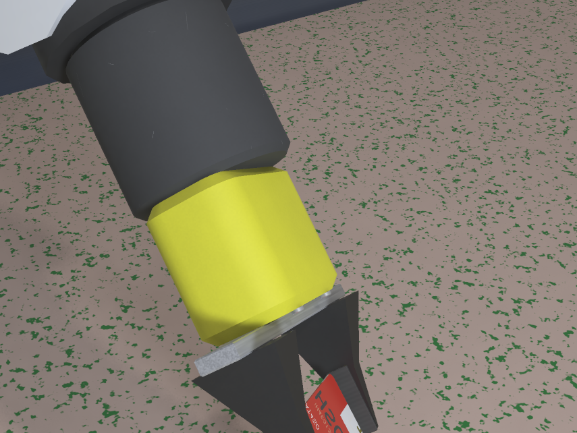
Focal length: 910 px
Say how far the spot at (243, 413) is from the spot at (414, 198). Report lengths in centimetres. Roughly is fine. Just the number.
44
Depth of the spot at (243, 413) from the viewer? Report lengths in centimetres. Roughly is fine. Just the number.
31
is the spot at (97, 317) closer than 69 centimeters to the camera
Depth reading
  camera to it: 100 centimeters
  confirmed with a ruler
No
